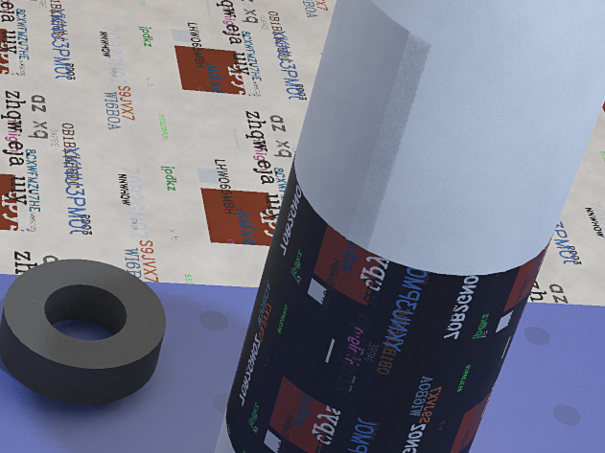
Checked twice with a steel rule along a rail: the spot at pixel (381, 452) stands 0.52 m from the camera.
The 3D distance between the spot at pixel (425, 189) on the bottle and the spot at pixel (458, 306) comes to 0.04 m.
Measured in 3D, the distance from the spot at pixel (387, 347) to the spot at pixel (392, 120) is 0.07 m.
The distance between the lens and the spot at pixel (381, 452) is 0.52 m.
